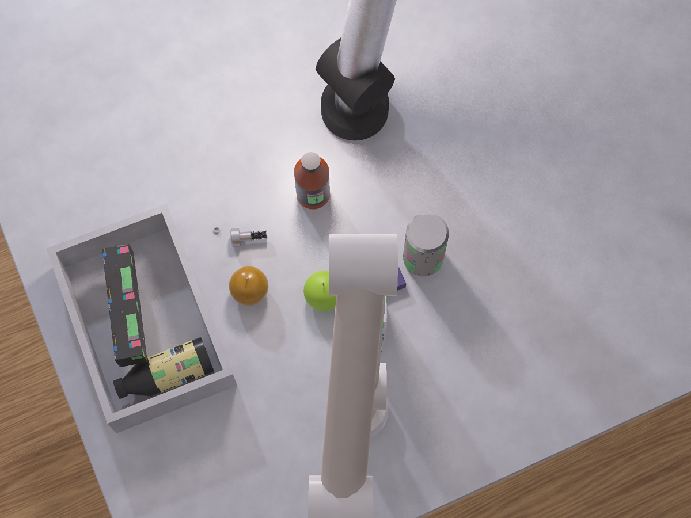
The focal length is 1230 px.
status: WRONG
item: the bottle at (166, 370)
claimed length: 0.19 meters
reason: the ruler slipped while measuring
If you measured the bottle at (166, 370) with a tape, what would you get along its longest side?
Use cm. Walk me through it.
Distance from the camera ~ 187.8 cm
Opposite edges: (116, 390), (207, 354)
Apparent size = sqrt((207 - 116)**2 + (390 - 354)**2) = 98 px
Actual size = distance from the camera * apparent size / focal length = 187.8 * 98 / 1230 = 15.0 cm
